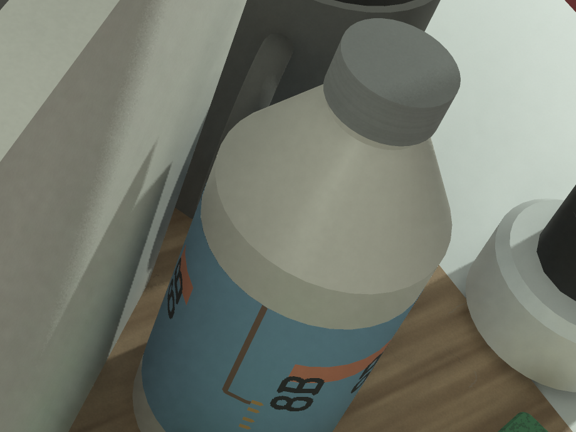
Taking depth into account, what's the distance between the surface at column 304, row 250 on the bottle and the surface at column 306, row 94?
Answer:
~40 mm.
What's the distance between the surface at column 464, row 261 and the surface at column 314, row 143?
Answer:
~195 mm.
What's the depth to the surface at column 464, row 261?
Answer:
~461 mm.
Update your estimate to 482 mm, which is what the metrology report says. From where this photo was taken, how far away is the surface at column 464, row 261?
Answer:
482 mm.
